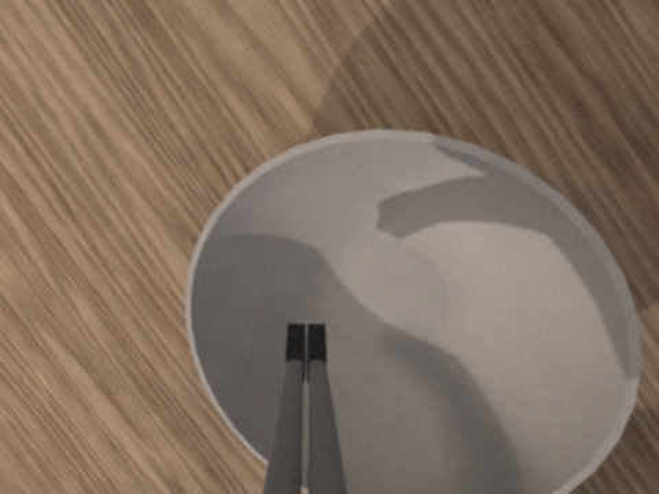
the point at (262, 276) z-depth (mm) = 181
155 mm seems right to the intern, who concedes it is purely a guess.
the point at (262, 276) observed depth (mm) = 181
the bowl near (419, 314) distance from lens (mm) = 181
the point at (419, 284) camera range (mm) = 177
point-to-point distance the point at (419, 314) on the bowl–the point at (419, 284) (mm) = 17
